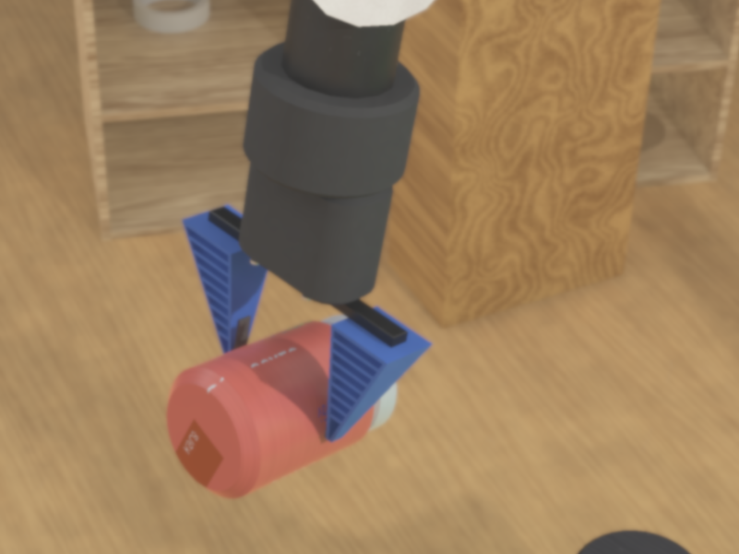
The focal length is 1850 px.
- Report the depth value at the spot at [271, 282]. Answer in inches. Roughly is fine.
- roughly 84 in
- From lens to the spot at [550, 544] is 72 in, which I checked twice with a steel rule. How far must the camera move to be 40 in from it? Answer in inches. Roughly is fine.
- 32 in
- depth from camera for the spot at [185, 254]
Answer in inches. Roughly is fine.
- roughly 86 in
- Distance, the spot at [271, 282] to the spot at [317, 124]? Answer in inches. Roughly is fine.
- roughly 55 in
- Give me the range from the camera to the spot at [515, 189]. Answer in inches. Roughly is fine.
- roughly 79 in
